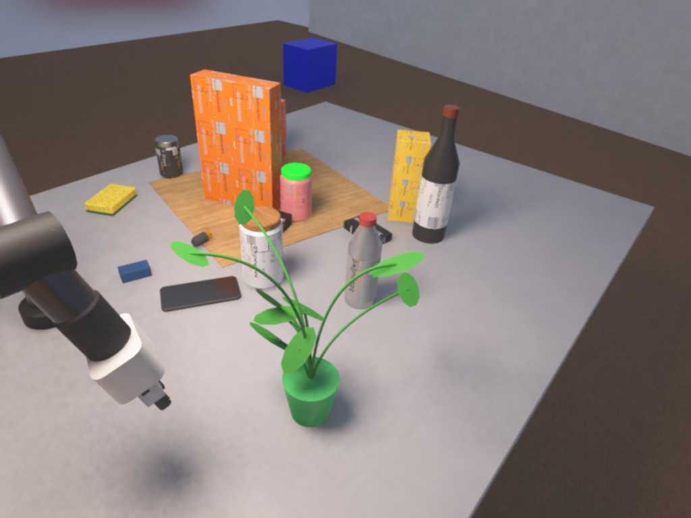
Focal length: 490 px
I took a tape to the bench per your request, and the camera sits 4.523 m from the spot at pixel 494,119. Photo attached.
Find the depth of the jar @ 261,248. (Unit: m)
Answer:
That's 1.037 m.
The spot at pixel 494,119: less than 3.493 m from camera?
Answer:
no
